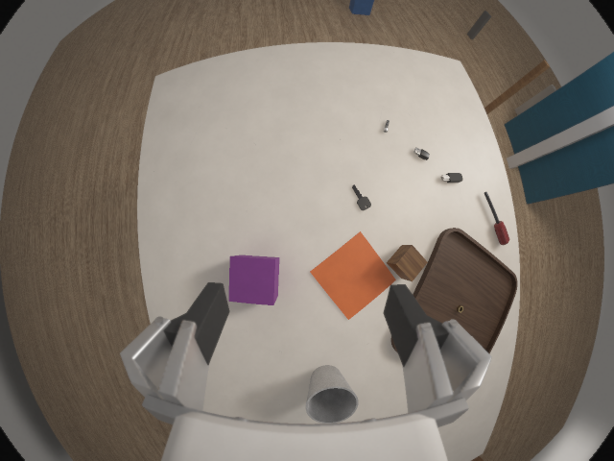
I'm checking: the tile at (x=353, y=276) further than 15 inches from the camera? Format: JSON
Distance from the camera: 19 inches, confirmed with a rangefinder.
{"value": true}
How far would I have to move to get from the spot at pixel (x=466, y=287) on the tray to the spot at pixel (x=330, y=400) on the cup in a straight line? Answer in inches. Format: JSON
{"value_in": 18}
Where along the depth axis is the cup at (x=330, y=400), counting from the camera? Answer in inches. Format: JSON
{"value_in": 16}
